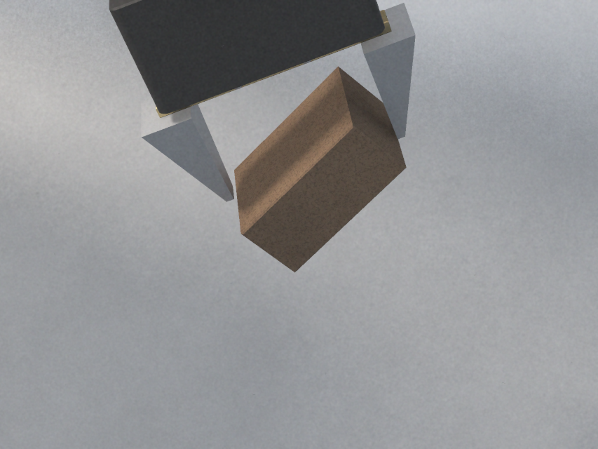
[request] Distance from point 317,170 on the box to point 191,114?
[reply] About 0.064 meters.
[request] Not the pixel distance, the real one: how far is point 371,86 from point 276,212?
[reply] It's about 0.286 meters.
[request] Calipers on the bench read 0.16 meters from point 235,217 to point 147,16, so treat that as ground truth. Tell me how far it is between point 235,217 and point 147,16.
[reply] Straight line: 0.16 meters.
